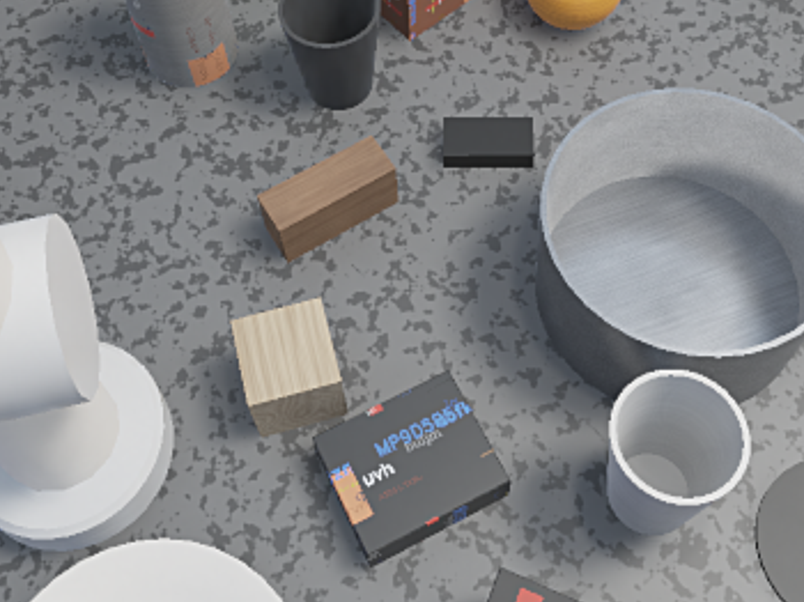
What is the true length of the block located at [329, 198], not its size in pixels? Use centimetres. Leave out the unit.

8.8

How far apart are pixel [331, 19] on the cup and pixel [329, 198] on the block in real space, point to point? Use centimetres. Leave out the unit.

14.4

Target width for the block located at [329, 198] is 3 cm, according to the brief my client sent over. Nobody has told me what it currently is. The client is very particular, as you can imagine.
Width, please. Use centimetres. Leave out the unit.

4.6

